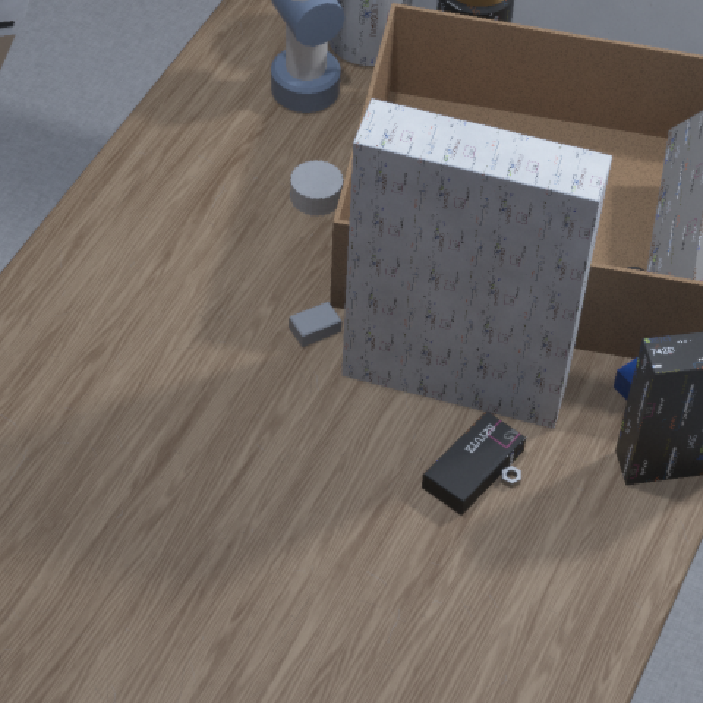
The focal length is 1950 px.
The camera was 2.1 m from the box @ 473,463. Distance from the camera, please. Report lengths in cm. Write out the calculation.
Distance from the camera = 210.0 cm (given)
No estimate is needed, so the answer is 210.0 cm.
